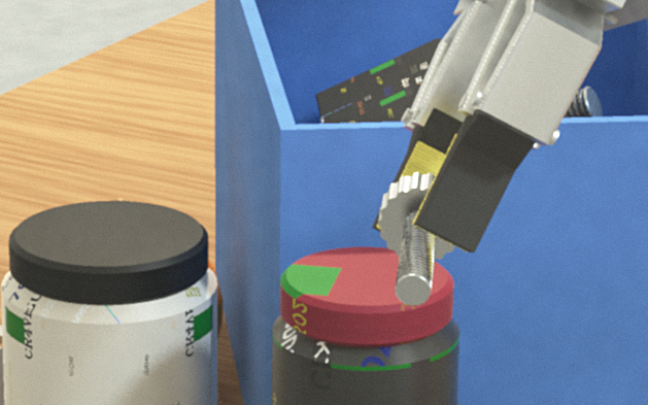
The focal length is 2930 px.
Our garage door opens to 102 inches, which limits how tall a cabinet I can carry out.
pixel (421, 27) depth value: 52.5 inches
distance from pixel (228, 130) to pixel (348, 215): 9.1 inches
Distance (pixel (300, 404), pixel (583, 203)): 5.4 inches
